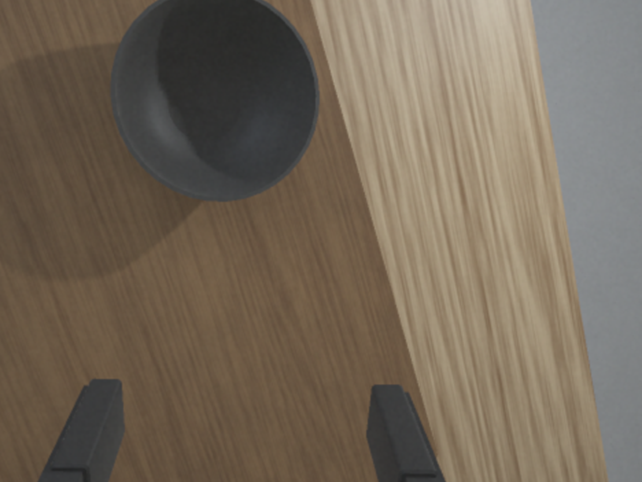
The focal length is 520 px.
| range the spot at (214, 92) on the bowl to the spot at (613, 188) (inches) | 70.3 |
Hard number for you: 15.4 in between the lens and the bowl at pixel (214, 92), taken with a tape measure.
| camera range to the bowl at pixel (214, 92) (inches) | 15.4 |
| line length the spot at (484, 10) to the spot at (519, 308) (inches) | 11.4 |
